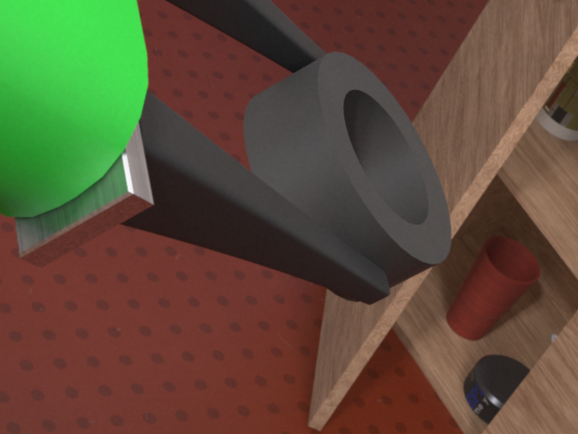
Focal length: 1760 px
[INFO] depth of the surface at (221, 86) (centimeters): 212.5
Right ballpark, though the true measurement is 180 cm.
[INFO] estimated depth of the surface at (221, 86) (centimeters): 180
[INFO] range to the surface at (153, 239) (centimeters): 159.2
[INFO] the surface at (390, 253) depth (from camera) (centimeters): 30.1
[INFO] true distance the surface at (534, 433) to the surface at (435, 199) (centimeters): 120.3
